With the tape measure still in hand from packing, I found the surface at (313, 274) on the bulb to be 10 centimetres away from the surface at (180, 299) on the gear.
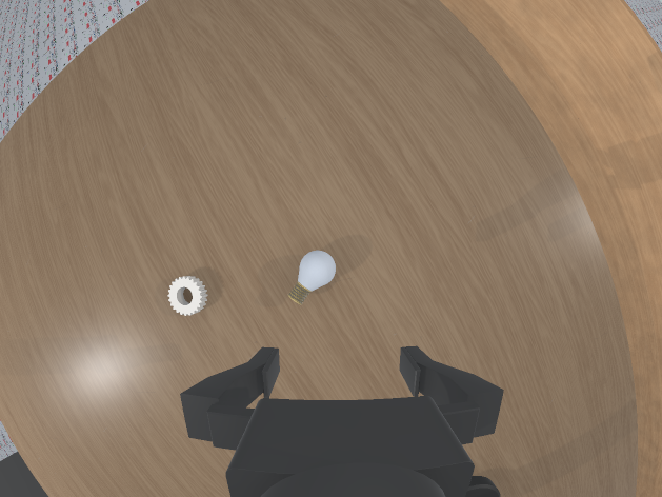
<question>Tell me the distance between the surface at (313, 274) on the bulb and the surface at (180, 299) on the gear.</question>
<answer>10 centimetres, as you mentioned.</answer>
